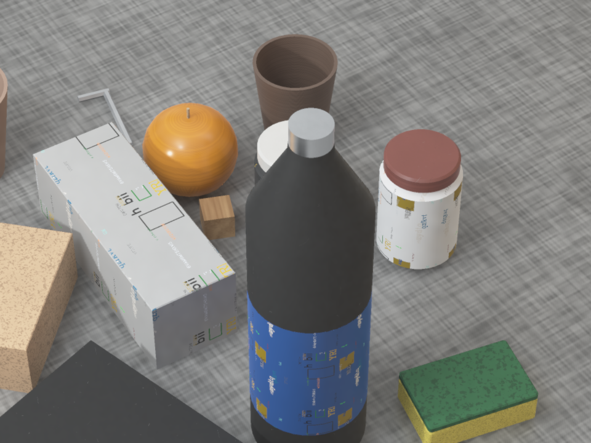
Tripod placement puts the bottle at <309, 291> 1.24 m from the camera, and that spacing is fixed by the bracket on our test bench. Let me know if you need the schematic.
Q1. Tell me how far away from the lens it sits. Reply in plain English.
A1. Measured from the camera, the bottle at <309, 291> is 1.24 m away.

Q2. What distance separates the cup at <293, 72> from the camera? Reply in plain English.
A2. The camera is separated from the cup at <293, 72> by 1.61 m.

